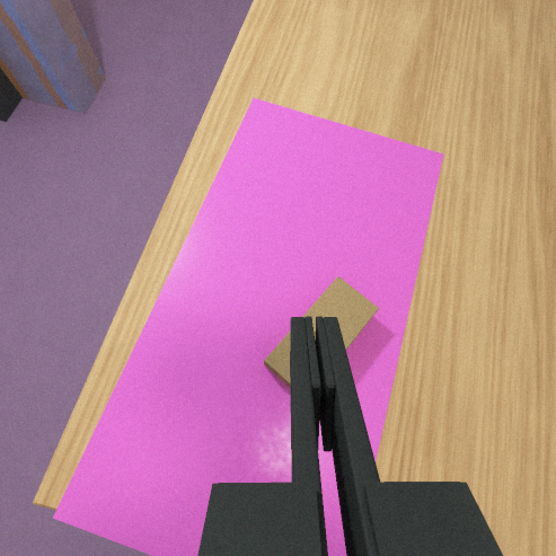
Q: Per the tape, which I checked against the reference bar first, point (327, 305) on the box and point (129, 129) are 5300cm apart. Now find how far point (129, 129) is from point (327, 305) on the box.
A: About 116.8cm, going by the photo. Is 5300cm a typo?
